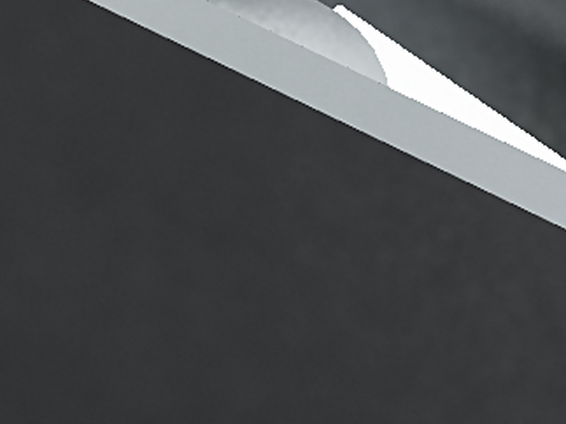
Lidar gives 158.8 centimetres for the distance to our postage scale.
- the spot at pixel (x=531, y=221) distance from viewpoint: 24.4 centimetres
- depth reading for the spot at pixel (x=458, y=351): 26.1 centimetres
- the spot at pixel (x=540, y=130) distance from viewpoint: 54.8 centimetres
